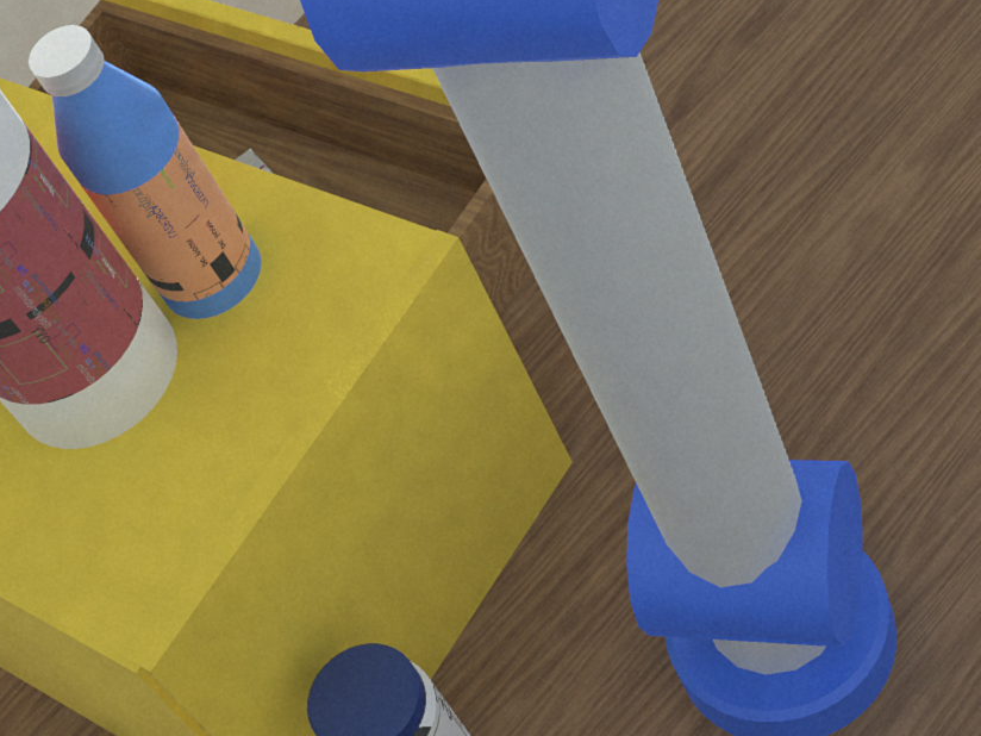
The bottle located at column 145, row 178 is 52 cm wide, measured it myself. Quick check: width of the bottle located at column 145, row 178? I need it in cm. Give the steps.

52 cm can't be right, so I'll go by the picture.
Depth: about 93.3 cm
Endpoints: (93, 201), (187, 138)
Size in the image = sqrt((187 - 93)^2 + (201 - 138)^2) = 113 px
Focal length: about 2030 px
Real size = depth * size in the image / focal length = 93.3 * 113 / 2030 = 5.2 cm
